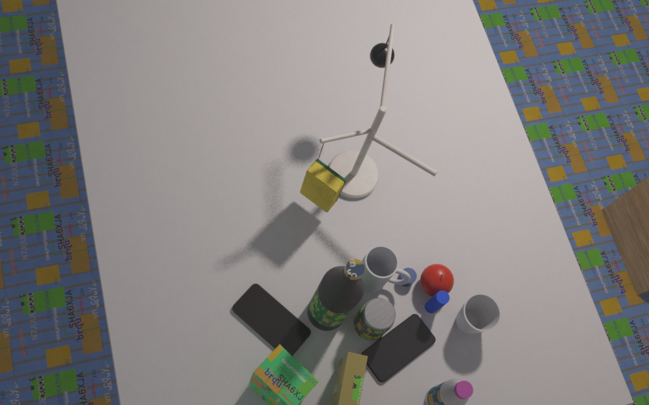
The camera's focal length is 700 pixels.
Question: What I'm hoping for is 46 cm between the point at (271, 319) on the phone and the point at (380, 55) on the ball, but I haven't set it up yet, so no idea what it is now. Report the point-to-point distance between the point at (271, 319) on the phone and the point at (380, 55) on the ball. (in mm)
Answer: 547

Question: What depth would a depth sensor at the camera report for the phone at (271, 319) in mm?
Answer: 1343

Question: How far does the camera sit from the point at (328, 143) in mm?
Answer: 1515

